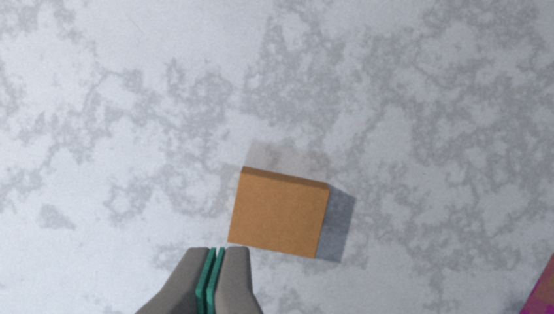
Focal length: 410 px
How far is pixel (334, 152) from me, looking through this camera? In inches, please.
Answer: Approximately 13.1 inches.
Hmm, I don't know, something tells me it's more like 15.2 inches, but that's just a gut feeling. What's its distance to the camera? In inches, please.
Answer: I'd estimate 13.1 inches.
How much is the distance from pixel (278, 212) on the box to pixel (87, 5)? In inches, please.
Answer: That's roughly 8.4 inches.
